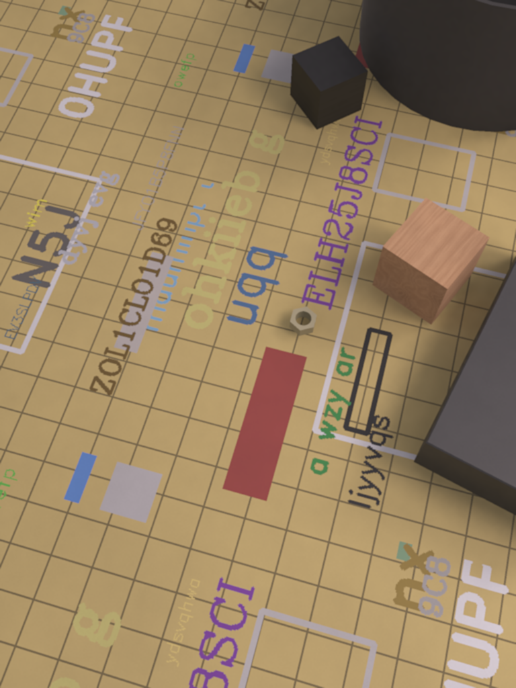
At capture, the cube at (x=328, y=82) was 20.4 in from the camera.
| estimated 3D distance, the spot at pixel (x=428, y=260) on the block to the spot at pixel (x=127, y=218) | 8 in |
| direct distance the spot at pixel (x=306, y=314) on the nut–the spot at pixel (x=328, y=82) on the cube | 6.5 in |
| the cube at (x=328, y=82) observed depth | 20.4 in |
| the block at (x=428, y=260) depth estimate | 17.7 in |
